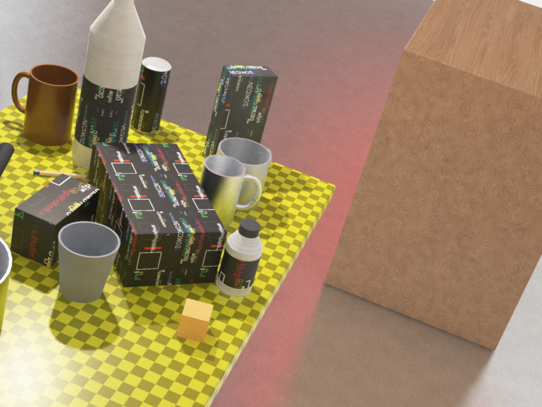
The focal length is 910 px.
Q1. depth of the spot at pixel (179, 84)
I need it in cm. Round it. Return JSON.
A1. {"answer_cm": 372}

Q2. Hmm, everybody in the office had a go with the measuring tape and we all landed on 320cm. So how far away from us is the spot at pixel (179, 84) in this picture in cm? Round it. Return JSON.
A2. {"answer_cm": 320}

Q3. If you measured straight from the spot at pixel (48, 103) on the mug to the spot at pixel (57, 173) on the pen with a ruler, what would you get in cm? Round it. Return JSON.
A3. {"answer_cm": 11}

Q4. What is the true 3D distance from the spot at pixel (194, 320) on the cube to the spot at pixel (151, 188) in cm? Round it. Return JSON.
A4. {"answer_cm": 20}

